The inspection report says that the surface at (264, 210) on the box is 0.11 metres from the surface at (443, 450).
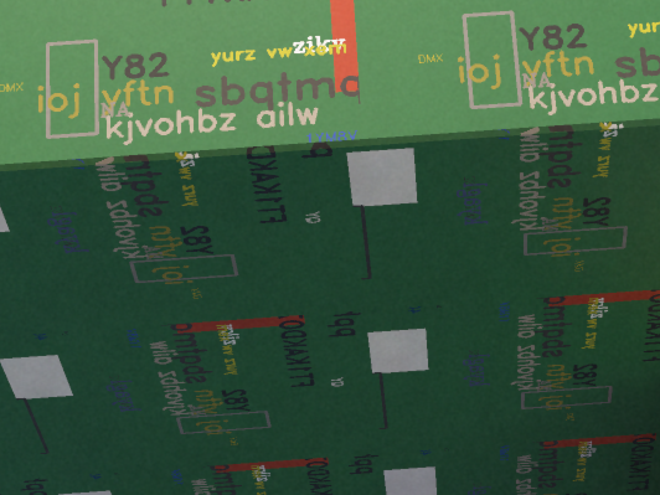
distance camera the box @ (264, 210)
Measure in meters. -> 0.406
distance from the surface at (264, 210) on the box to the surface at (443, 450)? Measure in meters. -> 0.11
